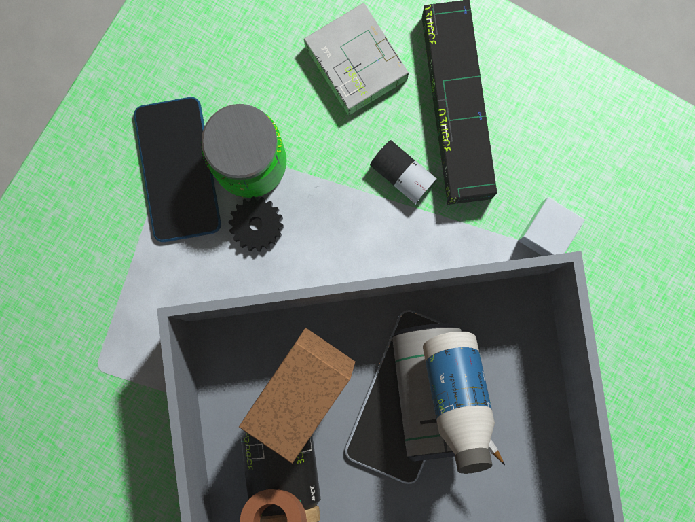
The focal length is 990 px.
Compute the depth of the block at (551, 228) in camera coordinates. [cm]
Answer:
Roughly 96.9cm
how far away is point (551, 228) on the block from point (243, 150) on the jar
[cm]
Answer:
Roughly 30.8cm
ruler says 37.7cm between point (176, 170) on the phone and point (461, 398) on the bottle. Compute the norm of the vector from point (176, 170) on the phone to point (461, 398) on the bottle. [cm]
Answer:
37.7cm
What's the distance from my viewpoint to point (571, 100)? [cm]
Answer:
Roughly 102cm
